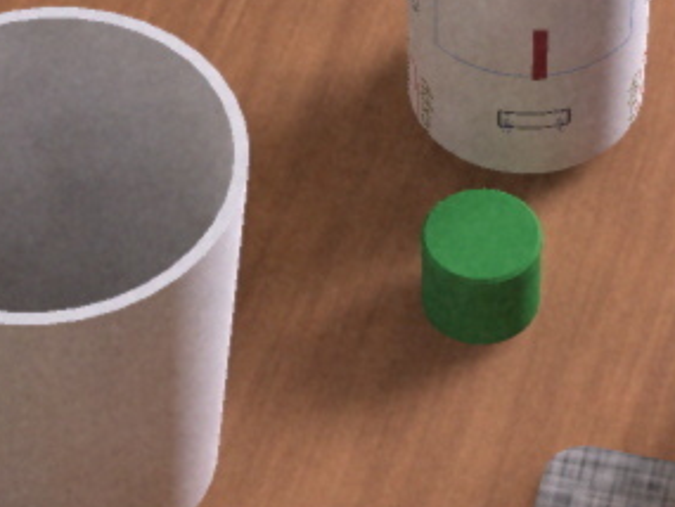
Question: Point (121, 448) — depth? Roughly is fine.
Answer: I'd say 70cm.

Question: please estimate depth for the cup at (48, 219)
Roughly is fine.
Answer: That's 74cm.

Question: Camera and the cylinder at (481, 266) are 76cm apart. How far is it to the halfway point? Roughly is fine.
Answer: That comes to 38cm.

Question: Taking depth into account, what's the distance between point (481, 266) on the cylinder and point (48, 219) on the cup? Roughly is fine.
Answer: 10cm

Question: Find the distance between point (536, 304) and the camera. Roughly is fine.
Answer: Depth: 78cm.

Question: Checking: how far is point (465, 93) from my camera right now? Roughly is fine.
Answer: The camera is 79cm from point (465, 93).

